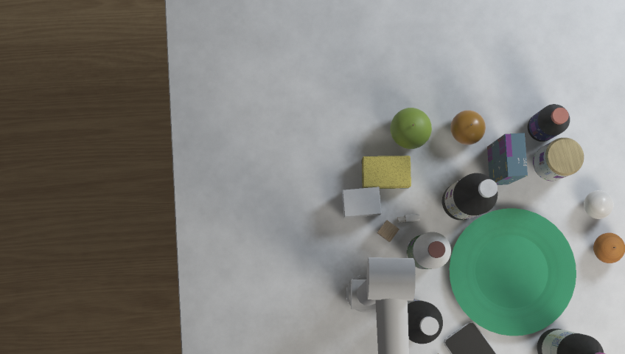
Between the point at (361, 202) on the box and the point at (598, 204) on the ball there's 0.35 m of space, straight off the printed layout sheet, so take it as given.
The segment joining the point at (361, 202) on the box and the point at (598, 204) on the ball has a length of 0.35 m.
